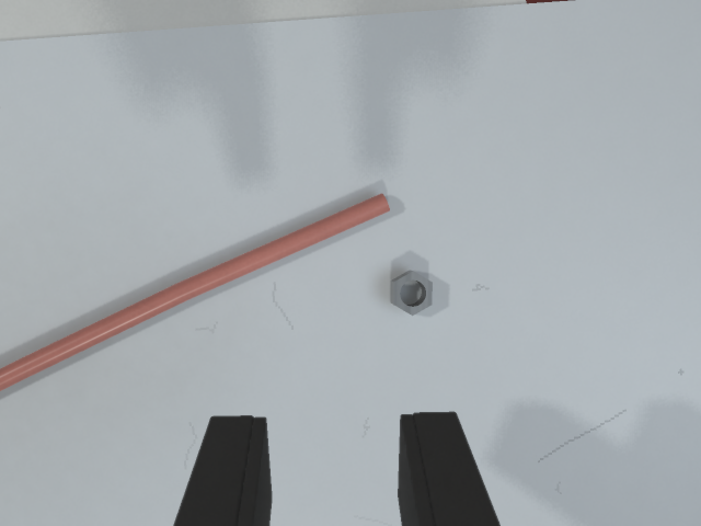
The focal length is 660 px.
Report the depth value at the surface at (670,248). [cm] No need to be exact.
Around 18 centimetres
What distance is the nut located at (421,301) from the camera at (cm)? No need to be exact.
Around 16 centimetres
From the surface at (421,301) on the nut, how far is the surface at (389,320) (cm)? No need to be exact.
Around 1 centimetre
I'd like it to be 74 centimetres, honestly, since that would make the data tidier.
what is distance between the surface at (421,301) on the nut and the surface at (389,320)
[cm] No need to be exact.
Around 1 centimetre
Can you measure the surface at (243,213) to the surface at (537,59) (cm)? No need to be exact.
Around 8 centimetres
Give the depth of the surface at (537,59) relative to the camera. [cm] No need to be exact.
Around 17 centimetres
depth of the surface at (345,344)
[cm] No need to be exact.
Around 17 centimetres
